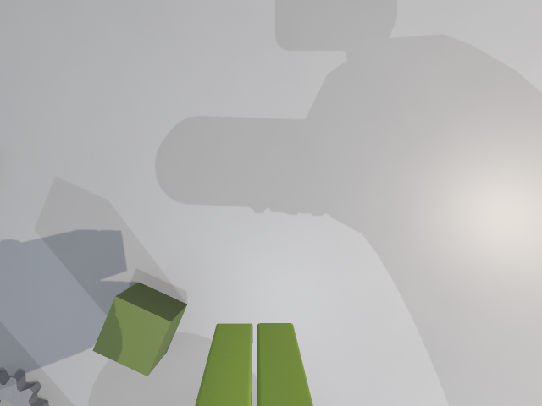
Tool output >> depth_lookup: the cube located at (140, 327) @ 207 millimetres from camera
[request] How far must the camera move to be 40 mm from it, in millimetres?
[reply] 167 mm
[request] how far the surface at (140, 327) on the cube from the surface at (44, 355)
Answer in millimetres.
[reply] 79 mm
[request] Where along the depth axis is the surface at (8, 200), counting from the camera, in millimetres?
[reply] 240 mm
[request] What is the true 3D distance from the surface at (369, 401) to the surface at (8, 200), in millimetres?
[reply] 227 mm
